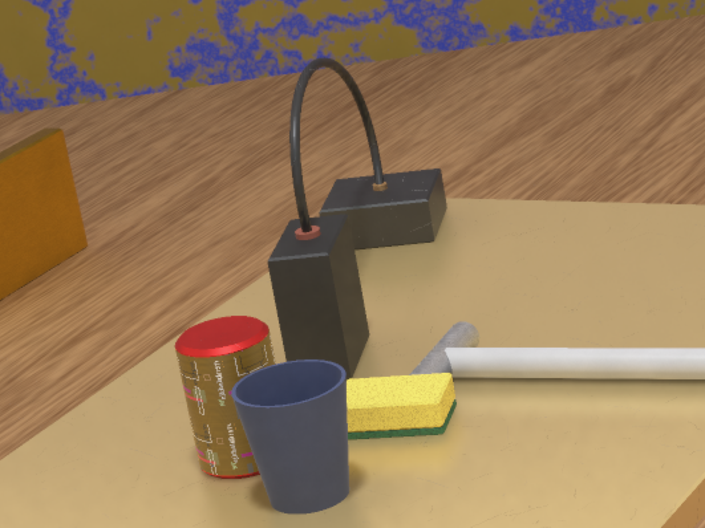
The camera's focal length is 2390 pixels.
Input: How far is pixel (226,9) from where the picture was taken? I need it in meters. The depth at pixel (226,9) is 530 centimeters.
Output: The camera is 5.3m from pixel (226,9).
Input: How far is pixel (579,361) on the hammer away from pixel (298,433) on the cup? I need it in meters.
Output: Straight line: 0.28m.
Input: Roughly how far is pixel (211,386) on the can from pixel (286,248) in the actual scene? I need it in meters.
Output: It comes to 0.2m.
